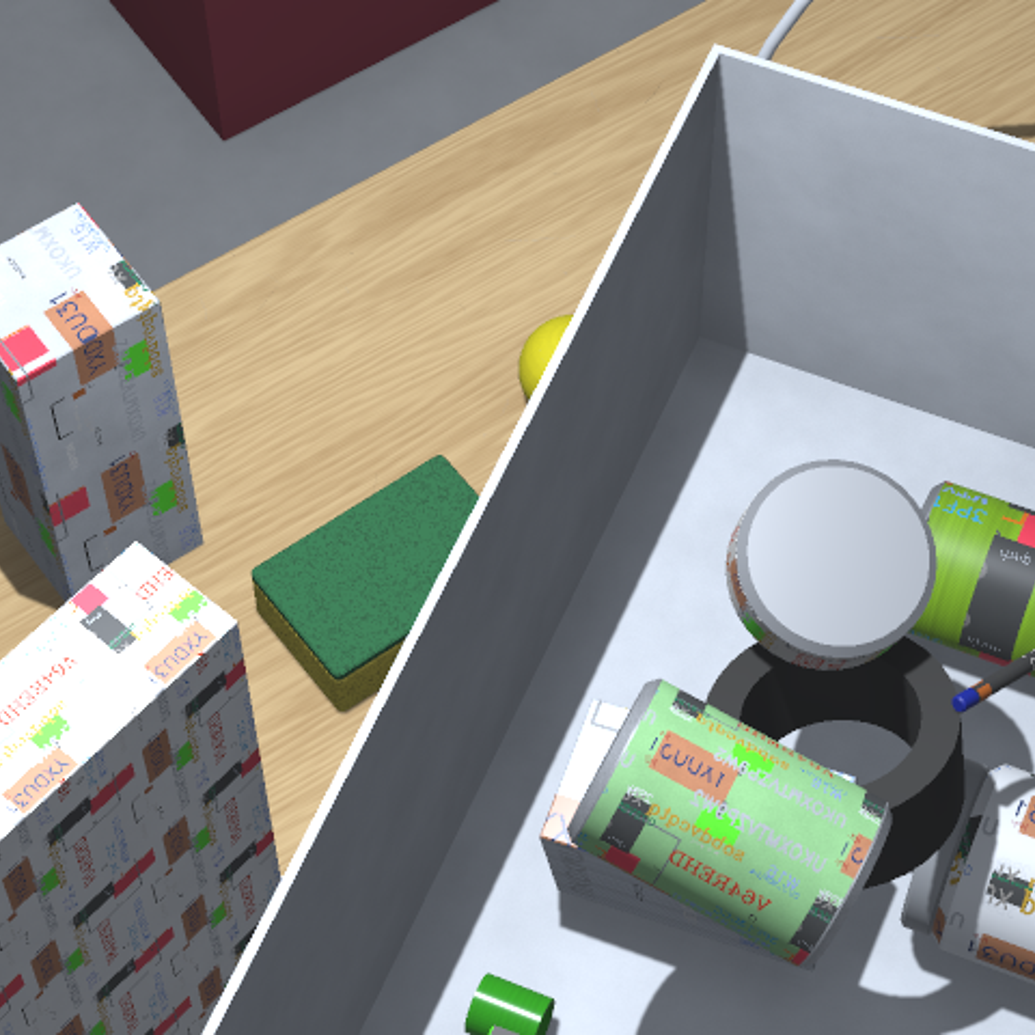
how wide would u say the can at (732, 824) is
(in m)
0.072m

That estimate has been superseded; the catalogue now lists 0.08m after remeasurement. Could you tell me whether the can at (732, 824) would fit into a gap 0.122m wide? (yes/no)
Yes

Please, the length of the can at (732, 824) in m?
0.121m

